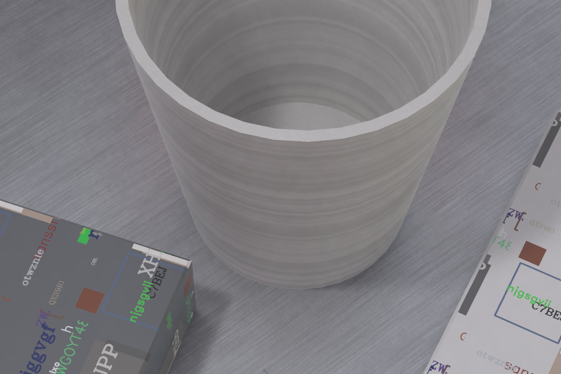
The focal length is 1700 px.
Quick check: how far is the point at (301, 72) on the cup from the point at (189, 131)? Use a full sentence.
A straight line from the point at (301, 72) on the cup to the point at (189, 131) would be 9.8 cm long.
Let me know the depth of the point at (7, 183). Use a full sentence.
The depth at the point at (7, 183) is 49.1 cm.
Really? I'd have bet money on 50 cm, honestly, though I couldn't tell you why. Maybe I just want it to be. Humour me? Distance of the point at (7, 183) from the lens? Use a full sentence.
The distance from the camera to the point at (7, 183) is 49.1 cm.
